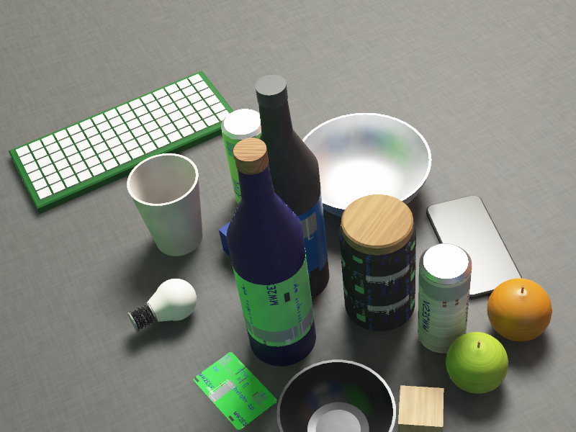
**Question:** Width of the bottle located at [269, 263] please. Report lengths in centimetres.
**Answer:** About 7.3 cm.

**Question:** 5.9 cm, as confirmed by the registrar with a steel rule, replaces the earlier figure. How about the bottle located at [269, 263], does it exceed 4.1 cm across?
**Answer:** Yes.

